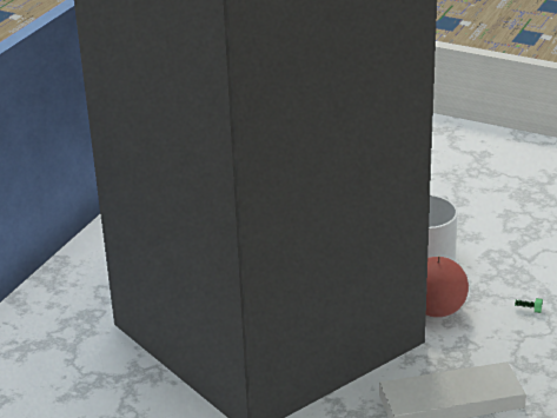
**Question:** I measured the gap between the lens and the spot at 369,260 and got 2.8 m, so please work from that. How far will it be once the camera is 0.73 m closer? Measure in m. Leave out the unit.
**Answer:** 2.07

